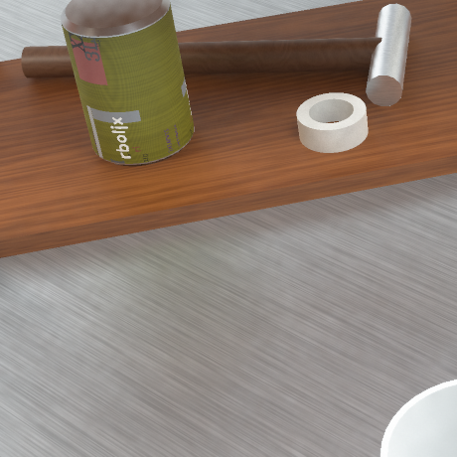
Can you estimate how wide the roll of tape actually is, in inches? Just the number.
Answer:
1.9
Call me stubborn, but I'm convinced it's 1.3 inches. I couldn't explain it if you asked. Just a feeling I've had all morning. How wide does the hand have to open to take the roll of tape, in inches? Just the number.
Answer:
1.9
